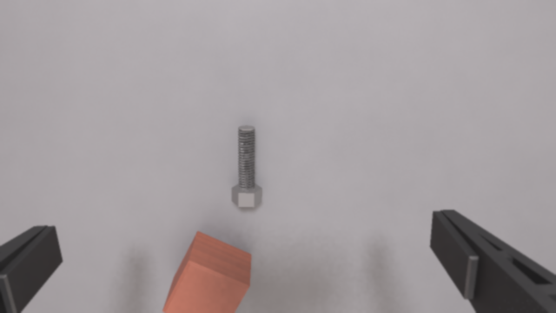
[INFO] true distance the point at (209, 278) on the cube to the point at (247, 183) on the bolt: 4.5 centimetres.
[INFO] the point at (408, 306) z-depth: 23.8 centimetres.
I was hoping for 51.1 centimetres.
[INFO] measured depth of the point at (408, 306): 23.8 centimetres.
